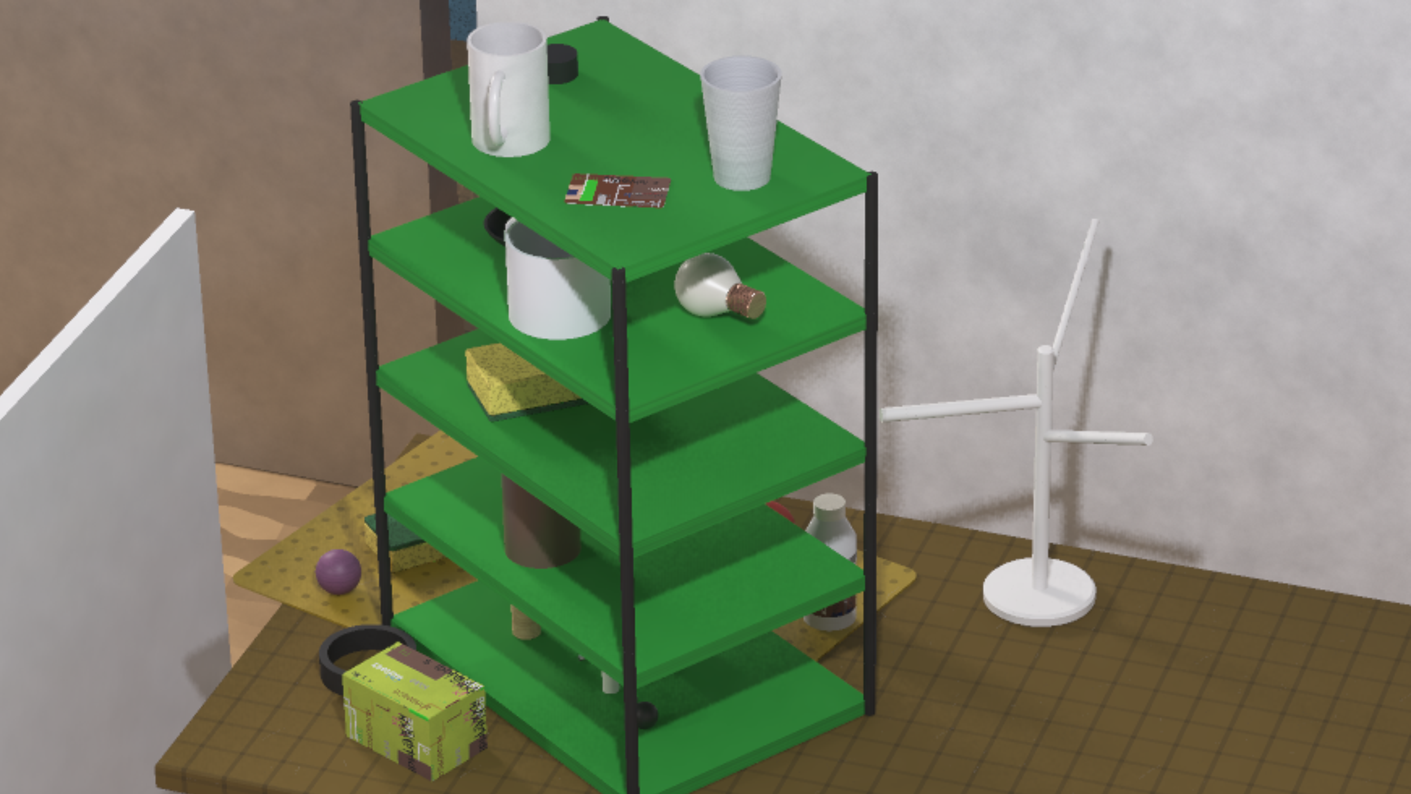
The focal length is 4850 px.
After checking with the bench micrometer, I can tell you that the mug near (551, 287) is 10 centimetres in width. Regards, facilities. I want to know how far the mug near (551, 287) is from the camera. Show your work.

Actual size = 10.0 cm (from the question)
Opposite edges: (507, 268), (600, 327)
Size in pixels = sqrt((600 - 507)^2 + (327 - 268)^2) = 110 px
Distance = focal length * actual size / size in pixels = 4850 * 10.0 / 110 = 440.9 cm
